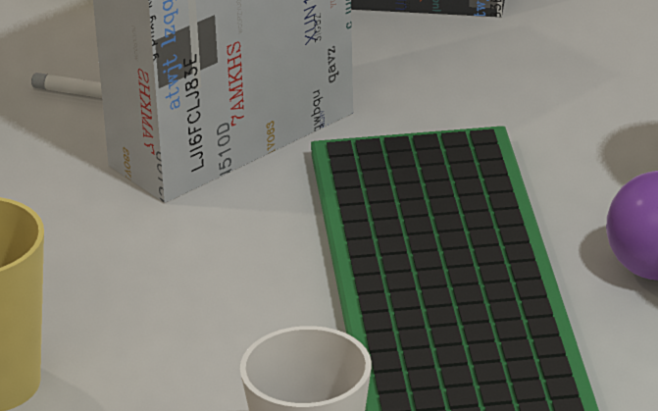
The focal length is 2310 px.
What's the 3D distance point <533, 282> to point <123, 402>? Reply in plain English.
Measured point to point, point <533, 282> and point <123, 402> are 0.26 metres apart.

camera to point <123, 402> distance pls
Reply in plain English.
Relative to the camera, point <123, 402> sits at a depth of 1.32 metres.

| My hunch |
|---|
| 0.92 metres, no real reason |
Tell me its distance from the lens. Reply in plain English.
Point <123, 402> sits 1.32 metres from the camera.

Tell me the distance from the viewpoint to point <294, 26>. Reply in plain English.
The range from the camera to point <294, 26> is 1.5 metres.

